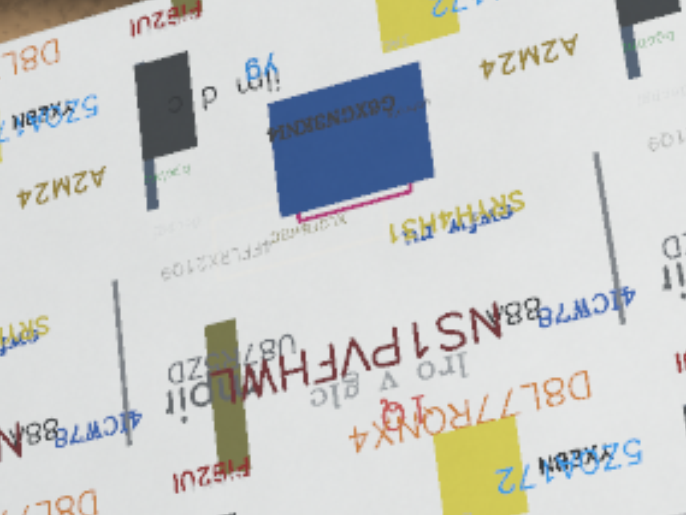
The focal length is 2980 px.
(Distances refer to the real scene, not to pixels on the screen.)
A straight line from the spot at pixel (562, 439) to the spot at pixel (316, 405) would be 37 mm long.
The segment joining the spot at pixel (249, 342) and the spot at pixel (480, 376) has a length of 36 mm.
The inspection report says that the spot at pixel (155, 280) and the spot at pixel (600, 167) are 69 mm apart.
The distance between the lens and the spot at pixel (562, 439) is 409 mm.
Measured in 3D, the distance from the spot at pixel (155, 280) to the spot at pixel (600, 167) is 69 mm.
